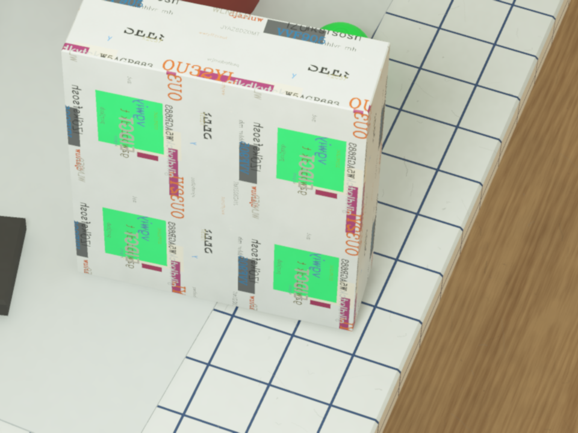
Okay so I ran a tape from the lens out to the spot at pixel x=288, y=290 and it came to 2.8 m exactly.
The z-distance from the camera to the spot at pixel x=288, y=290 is 2.8 m.
